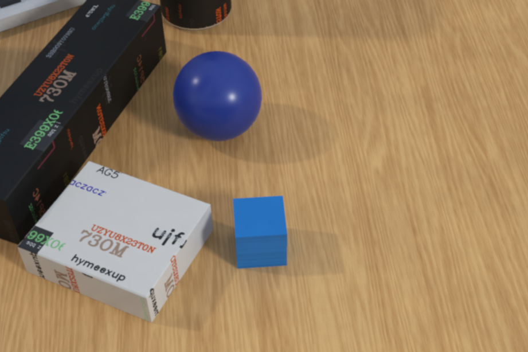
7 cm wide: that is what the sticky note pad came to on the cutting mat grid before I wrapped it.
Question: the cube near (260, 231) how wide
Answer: Around 2.9 cm

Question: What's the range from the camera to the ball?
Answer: Around 50.6 cm

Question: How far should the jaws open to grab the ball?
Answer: Around 5.5 cm

